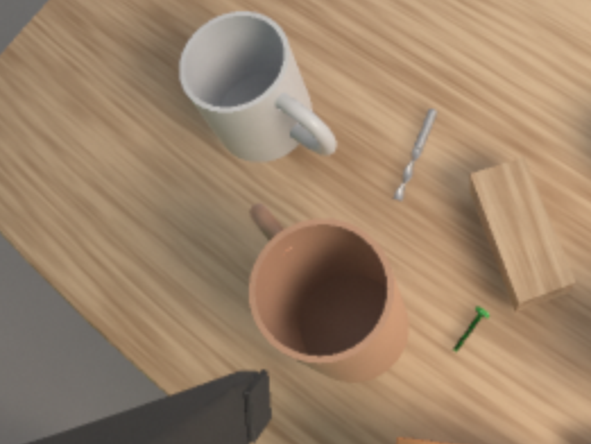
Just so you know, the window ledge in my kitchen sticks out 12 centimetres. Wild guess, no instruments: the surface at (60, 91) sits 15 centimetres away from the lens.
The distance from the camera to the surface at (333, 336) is 43.6 centimetres.
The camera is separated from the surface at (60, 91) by 53.5 centimetres.
